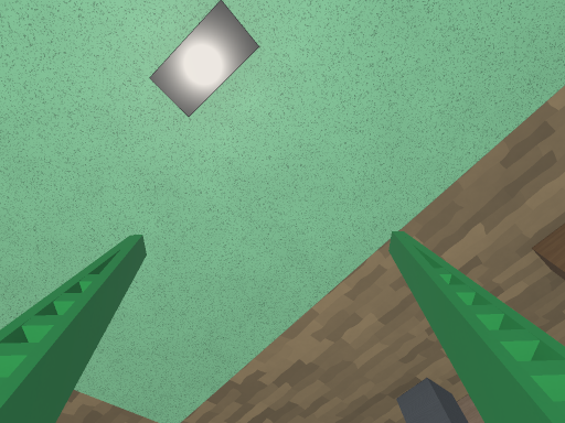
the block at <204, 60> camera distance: 318 mm
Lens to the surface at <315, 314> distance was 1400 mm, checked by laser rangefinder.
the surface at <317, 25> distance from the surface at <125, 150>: 248 mm
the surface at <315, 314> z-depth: 1400 mm
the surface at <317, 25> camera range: 333 mm
